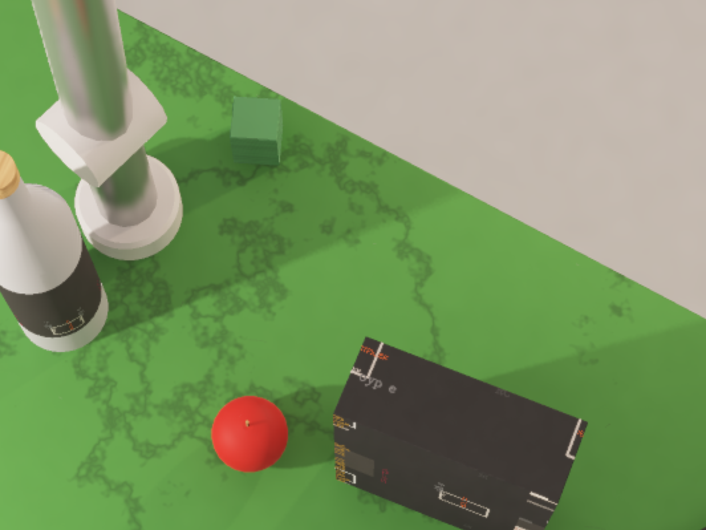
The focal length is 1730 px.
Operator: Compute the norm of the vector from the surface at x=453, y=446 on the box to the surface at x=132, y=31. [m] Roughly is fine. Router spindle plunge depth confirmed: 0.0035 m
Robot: 0.6
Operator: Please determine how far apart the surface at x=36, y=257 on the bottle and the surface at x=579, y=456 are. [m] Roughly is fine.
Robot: 0.5
